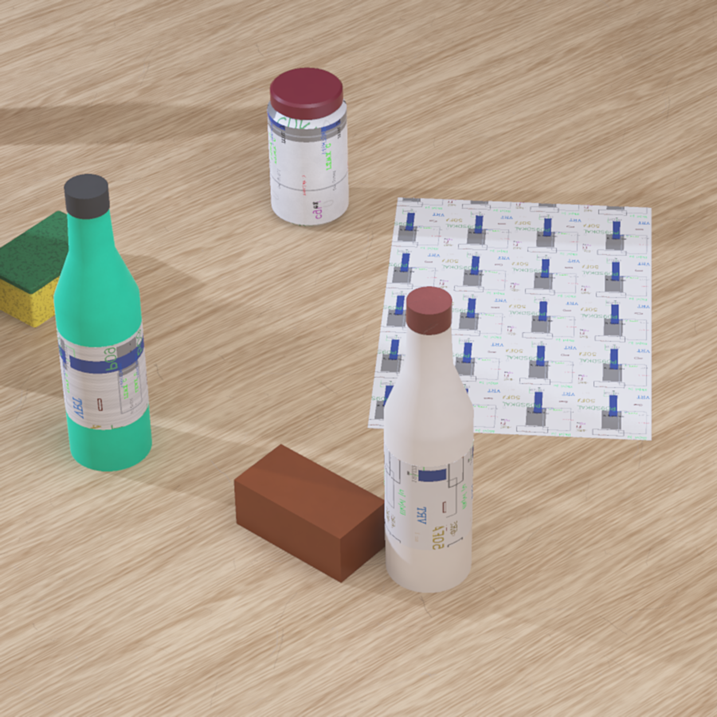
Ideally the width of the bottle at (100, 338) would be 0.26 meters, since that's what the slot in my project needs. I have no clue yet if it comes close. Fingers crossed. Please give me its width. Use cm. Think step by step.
Distance: about 183.4 cm
Edge pixels: (57, 327), (141, 318)
Apparent size = sqrt((141 - 57)^2 + (327 - 318)^2) = 84 px
Focal length: about 2620 px
Real size = distance * apparent size / focal length = 183.4 * 84 / 2620 = 5.9 cm
